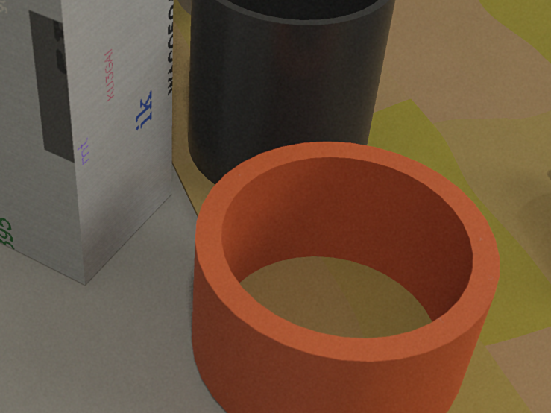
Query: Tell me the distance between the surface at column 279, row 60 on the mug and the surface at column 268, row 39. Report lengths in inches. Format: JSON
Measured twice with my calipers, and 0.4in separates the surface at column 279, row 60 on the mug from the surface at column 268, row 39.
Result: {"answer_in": 0.4}
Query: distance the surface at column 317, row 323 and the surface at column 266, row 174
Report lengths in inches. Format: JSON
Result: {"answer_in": 2.7}
